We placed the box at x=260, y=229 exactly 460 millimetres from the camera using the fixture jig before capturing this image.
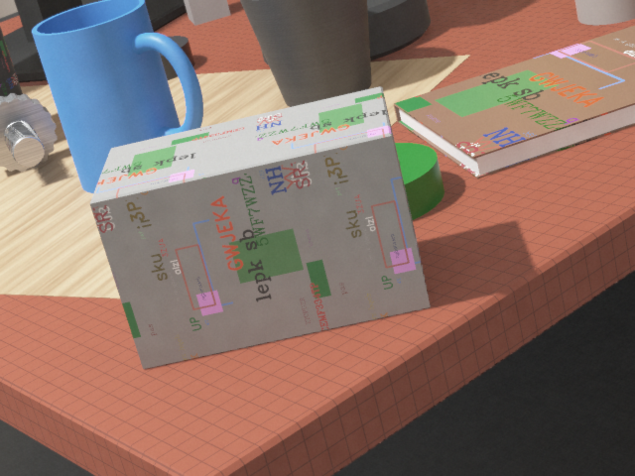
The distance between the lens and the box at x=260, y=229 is 460 millimetres.
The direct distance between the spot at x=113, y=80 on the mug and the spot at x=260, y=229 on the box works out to 206 millimetres.
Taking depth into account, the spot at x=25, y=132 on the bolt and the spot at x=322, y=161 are 288 millimetres apart.
